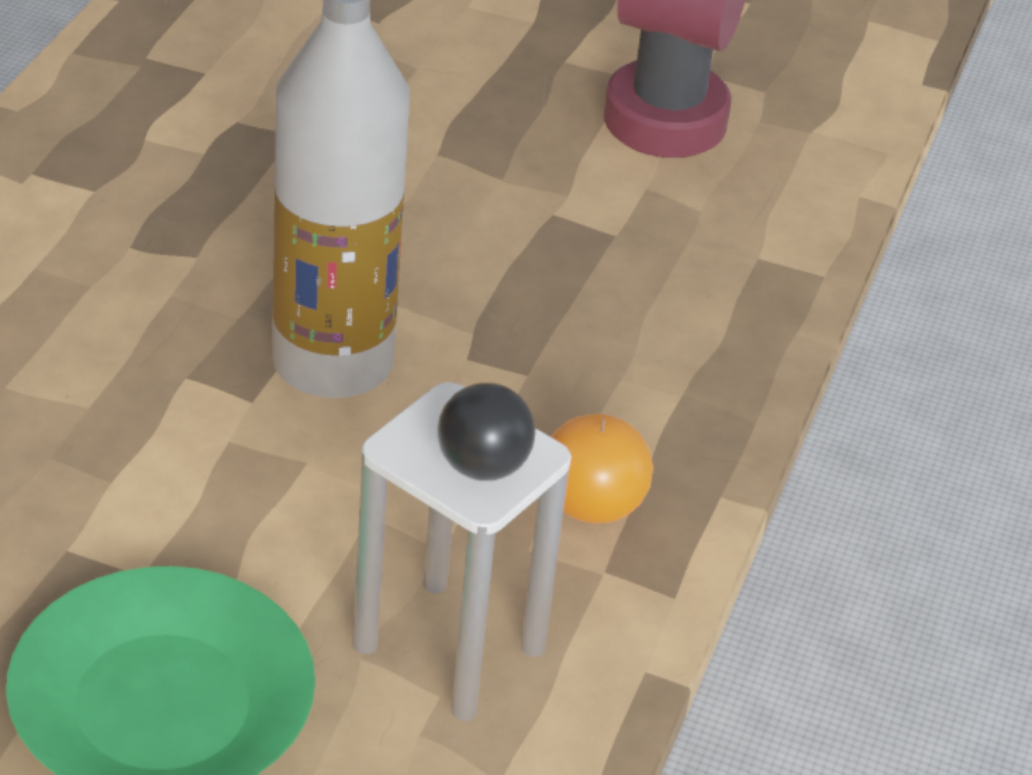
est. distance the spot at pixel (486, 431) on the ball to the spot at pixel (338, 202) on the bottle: 0.3 metres
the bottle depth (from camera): 1.5 metres
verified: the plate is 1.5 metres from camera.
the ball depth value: 1.4 metres
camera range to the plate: 1.5 metres
